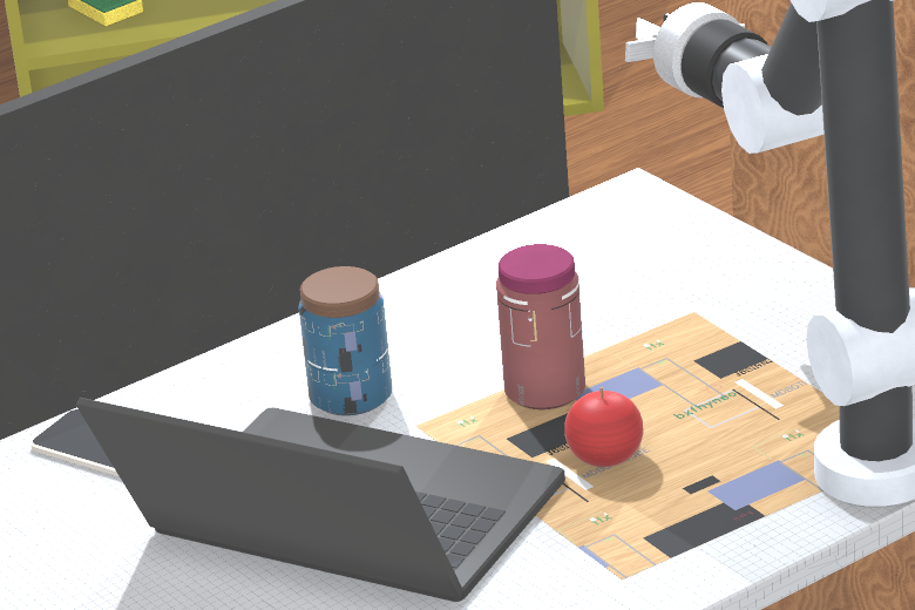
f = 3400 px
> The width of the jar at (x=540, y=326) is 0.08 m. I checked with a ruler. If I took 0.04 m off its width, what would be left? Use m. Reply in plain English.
That would be 0.04 m.
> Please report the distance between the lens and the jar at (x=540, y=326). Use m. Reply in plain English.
The jar at (x=540, y=326) has a depth from the camera of 3.35 m.
